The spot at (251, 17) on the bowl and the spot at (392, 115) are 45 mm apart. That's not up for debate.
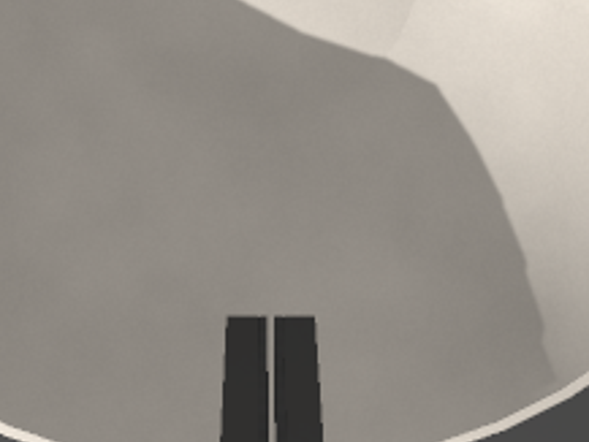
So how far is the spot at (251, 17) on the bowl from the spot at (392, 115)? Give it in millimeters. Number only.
45
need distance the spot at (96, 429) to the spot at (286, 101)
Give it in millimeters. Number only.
91
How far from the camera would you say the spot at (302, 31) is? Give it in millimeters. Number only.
221
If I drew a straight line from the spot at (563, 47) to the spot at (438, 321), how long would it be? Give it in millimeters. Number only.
72
